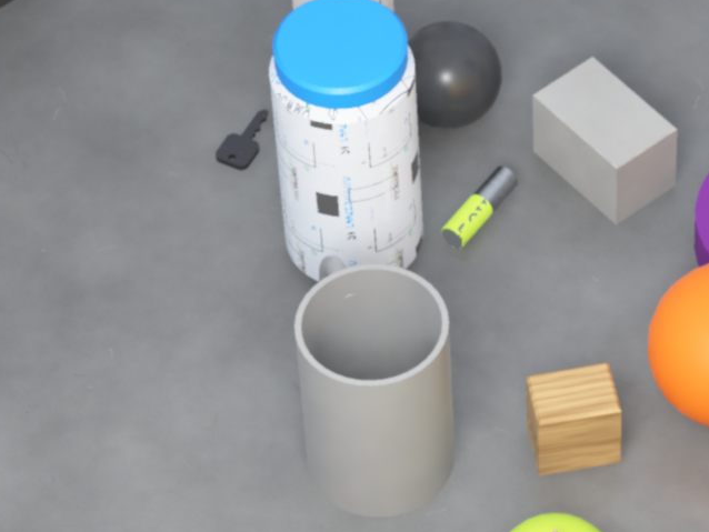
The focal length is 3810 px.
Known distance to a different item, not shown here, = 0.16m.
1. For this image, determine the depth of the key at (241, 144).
It's about 2.01m away.
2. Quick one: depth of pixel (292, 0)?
It's about 2.01m away.
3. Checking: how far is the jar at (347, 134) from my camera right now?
Somewhere near 1.85m.
